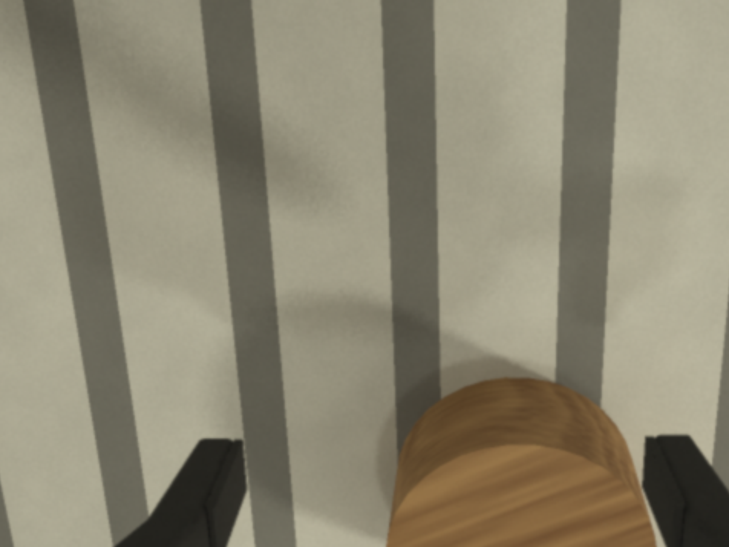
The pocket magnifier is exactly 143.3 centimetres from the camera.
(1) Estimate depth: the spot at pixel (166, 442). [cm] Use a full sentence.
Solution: The camera sees the spot at pixel (166, 442) at a depth of 22.5 centimetres.
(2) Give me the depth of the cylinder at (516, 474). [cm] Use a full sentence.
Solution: Along the camera's viewing axis, the cylinder at (516, 474) is 18.4 centimetres out.
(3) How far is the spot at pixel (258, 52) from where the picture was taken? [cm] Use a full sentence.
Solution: The range from the camera to the spot at pixel (258, 52) is 19 centimetres.
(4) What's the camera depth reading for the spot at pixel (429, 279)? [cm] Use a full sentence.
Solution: The z-distance from the camera to the spot at pixel (429, 279) is 20.3 centimetres.
